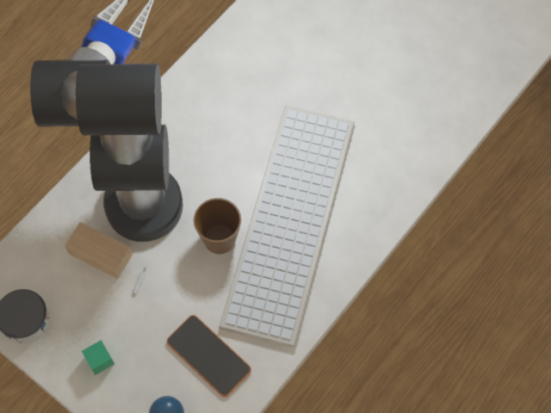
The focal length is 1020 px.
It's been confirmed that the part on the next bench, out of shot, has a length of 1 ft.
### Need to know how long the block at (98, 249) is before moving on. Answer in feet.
0.3

